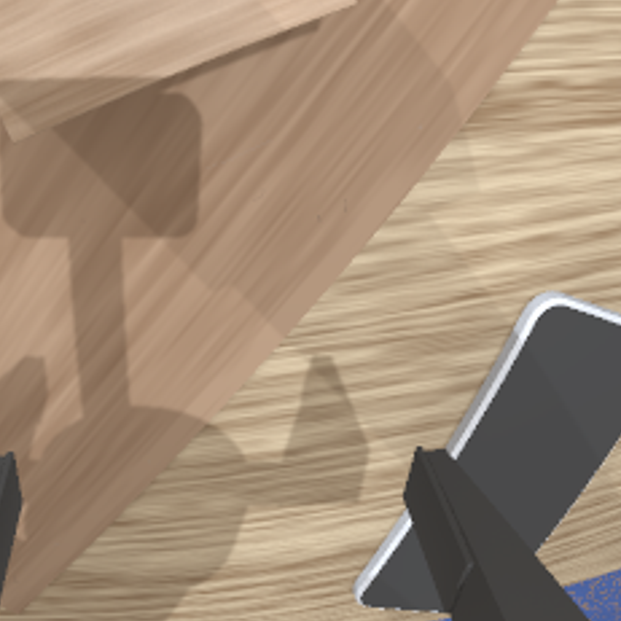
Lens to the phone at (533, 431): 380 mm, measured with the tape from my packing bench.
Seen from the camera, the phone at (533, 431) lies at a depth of 380 mm.
